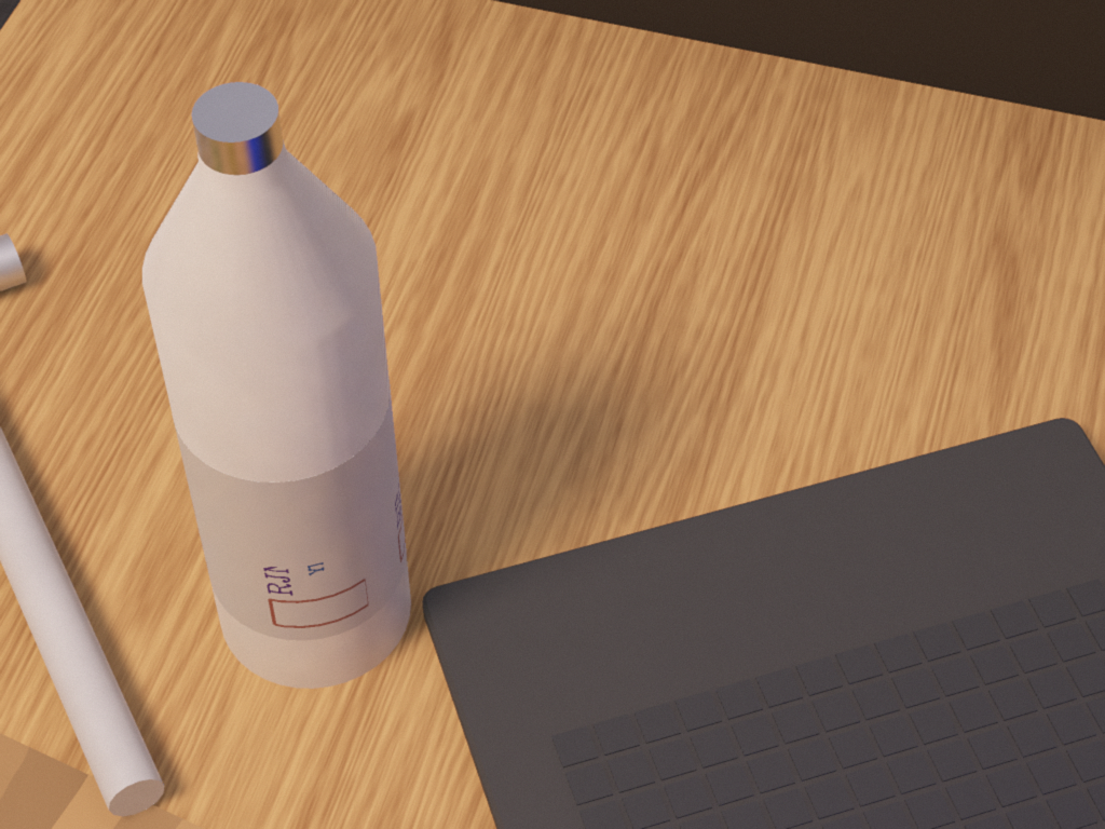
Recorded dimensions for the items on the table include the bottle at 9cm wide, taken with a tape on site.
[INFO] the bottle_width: 9cm
